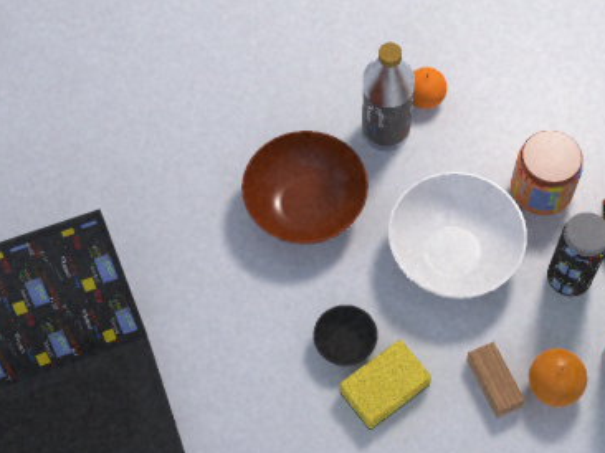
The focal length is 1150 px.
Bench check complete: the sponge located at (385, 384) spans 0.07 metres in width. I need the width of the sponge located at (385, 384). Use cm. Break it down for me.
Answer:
Real size = 7.0 cm (your figure)
There's nothing to calculate: the width is 7.0 cm.
